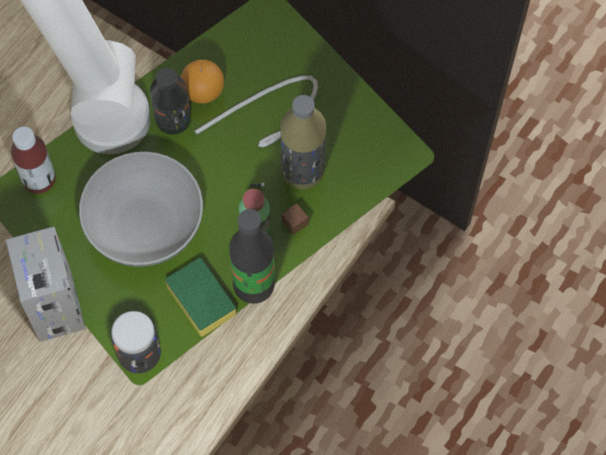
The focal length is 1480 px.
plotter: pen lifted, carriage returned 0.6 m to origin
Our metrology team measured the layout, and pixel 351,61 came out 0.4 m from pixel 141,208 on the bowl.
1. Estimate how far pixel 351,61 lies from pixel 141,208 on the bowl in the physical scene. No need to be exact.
Straight line: 0.4 m.
